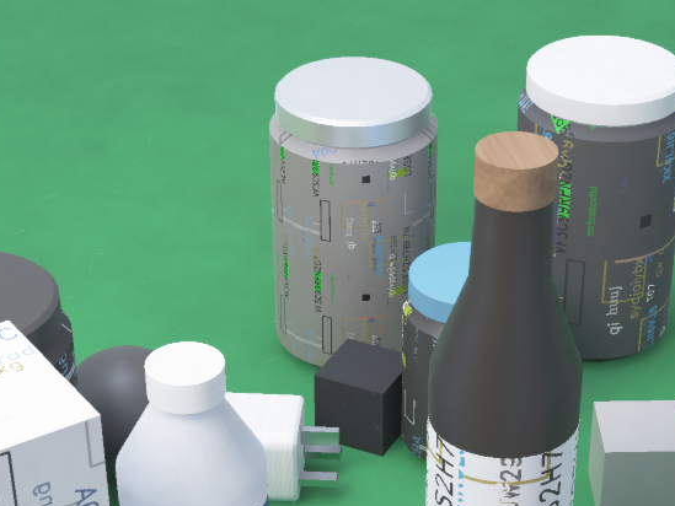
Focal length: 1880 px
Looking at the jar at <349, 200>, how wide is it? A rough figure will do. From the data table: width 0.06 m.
0.06 m

